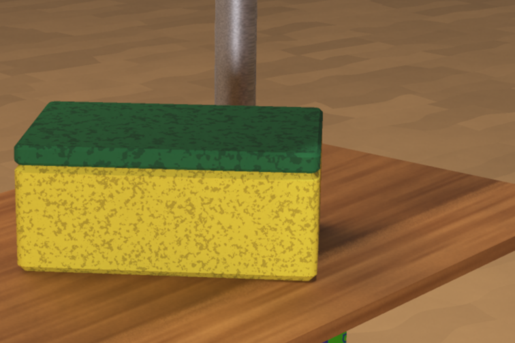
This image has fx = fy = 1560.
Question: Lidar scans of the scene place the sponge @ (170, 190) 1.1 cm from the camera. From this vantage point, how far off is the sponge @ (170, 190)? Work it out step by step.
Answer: 1.1 cm can't be right, so I'll go by the picture.
Real size ~ 8.9 cm
Edges: (15, 185), (320, 194)
Size in pixels = sqrt((320 - 15)**2 + (194 - 185)**2) = 305 px
Depth = focal length * real size / size in pixels = 1560 * 8.9 / 305 = 45.5 cm
